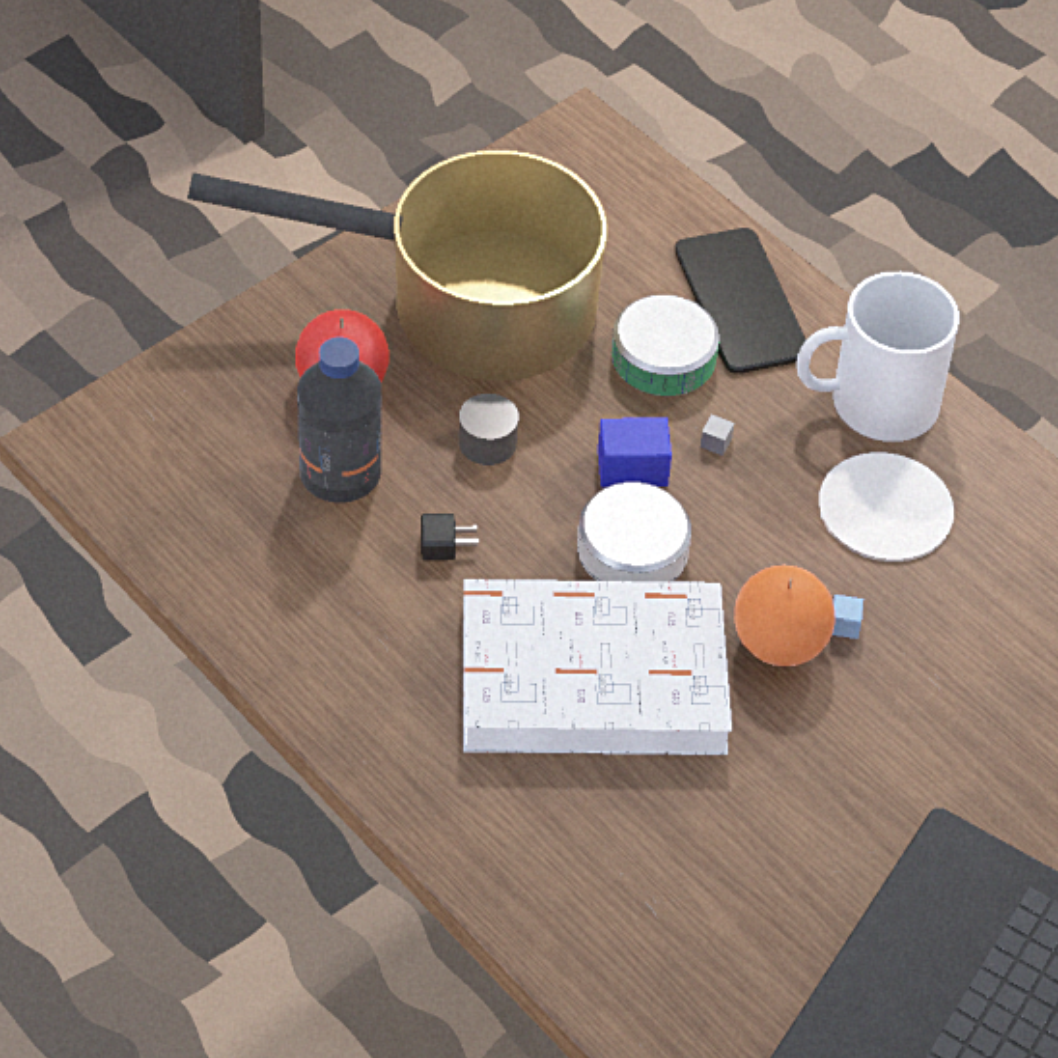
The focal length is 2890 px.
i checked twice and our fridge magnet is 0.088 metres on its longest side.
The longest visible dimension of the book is 0.2 metres.
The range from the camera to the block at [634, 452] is 2.2 metres.
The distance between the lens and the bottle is 2.2 metres.
